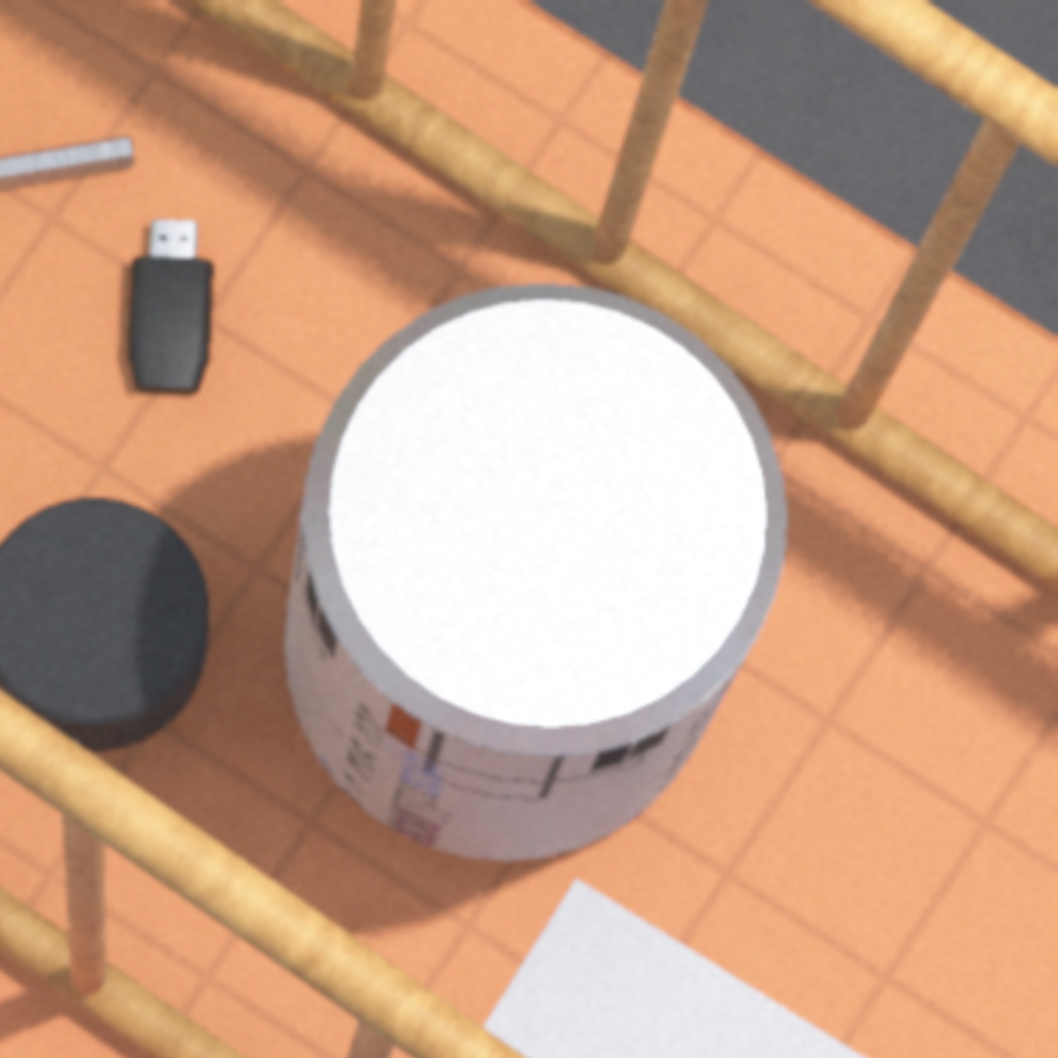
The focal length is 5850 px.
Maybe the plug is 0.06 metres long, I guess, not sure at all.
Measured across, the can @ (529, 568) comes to 0.07 metres.
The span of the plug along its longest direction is 0.03 metres.
